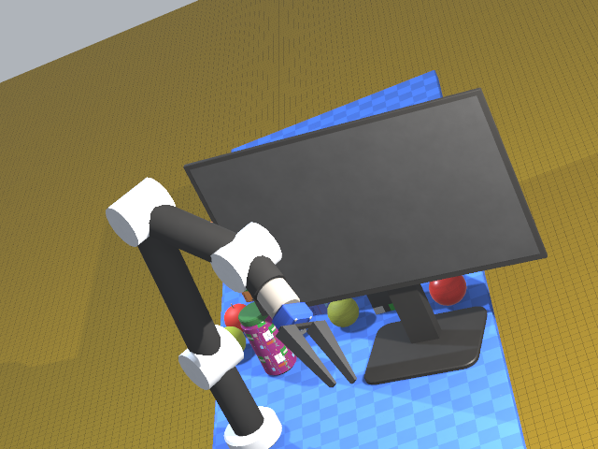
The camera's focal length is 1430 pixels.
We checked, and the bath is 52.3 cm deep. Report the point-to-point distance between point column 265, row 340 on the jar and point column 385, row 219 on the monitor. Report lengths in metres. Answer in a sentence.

The distance from point column 265, row 340 on the jar to point column 385, row 219 on the monitor is 0.38 m.

